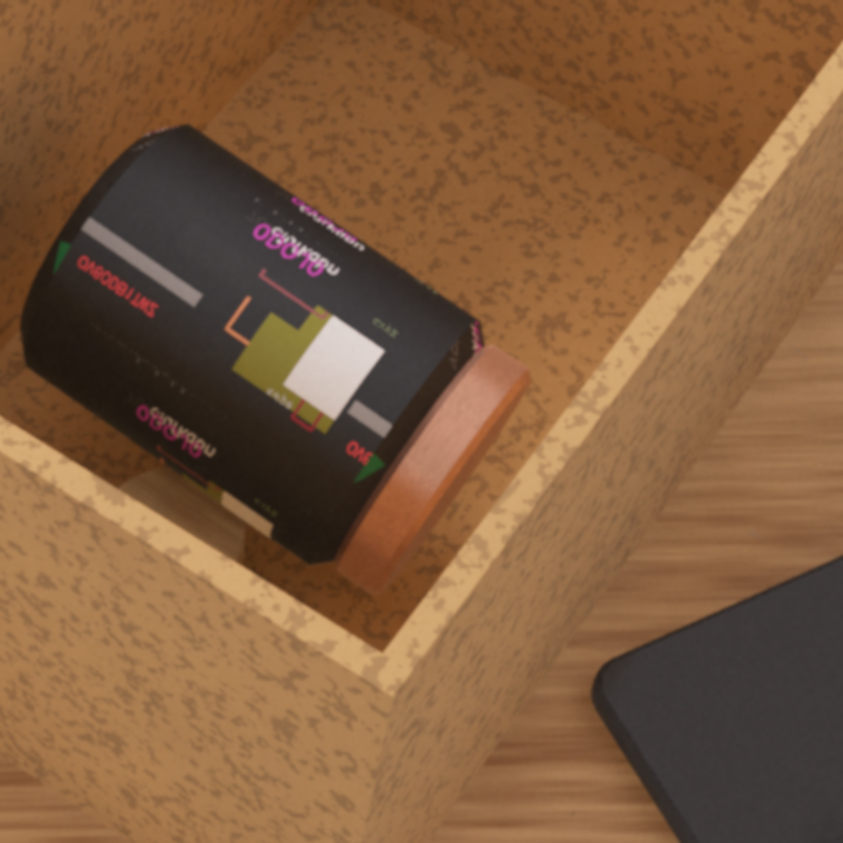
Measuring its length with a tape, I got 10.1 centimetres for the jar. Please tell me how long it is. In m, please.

0.101 m

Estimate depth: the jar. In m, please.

0.46 m

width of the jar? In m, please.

0.064 m

